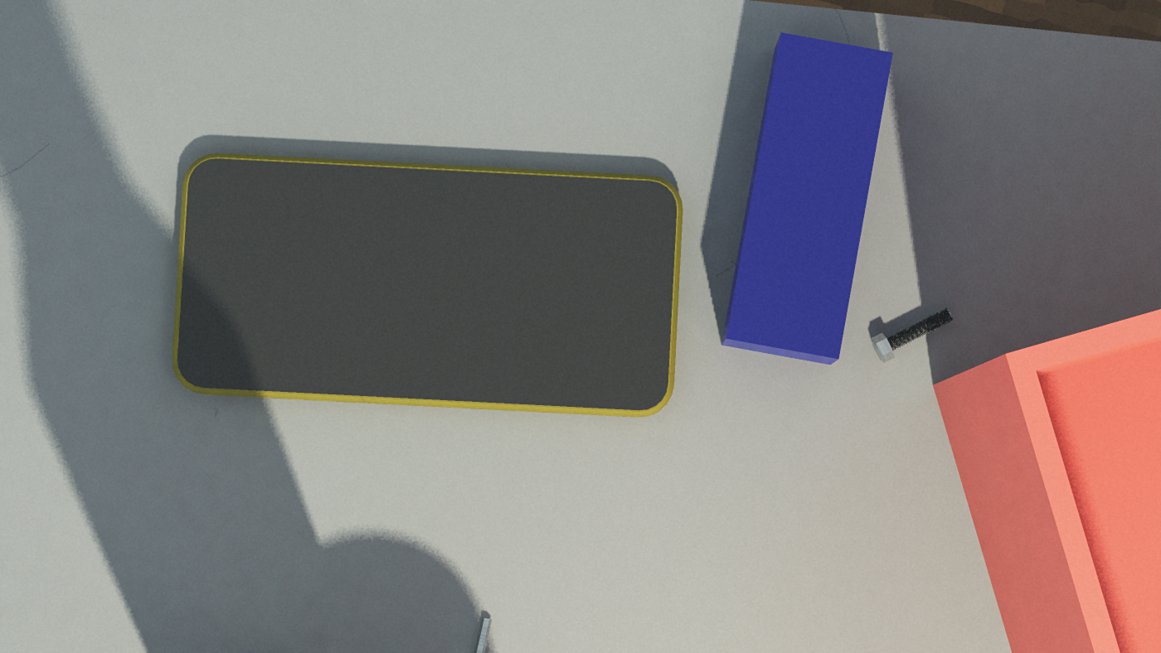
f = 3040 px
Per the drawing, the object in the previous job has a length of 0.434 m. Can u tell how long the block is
0.1 m
